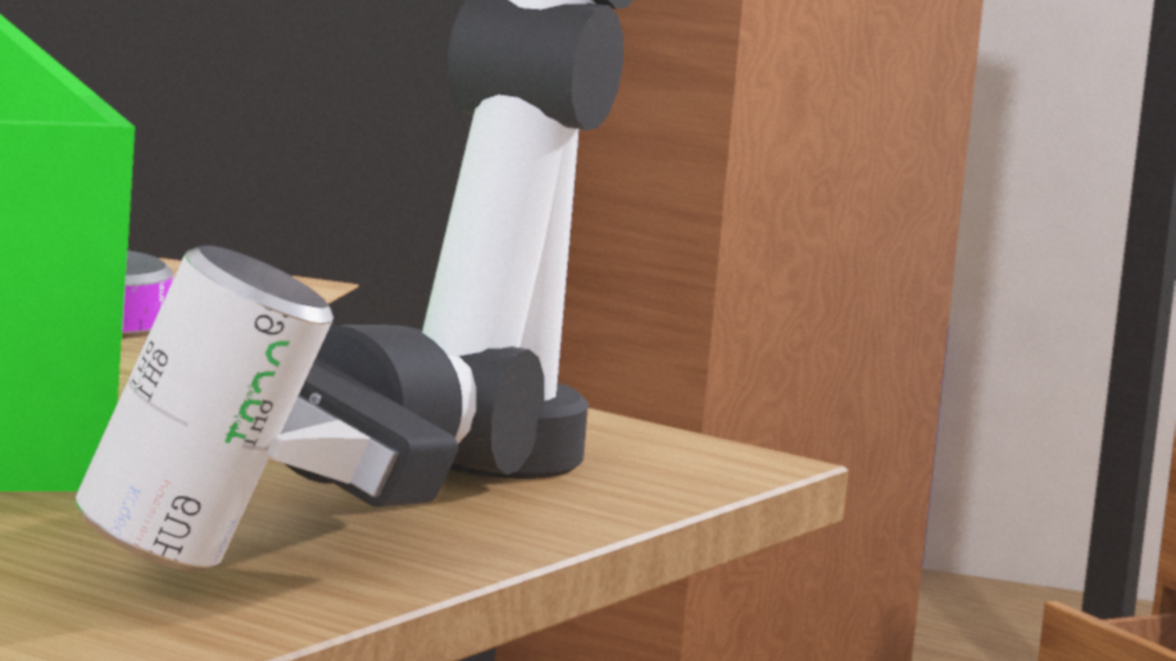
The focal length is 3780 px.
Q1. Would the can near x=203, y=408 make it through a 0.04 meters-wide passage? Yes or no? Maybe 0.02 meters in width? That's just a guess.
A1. no

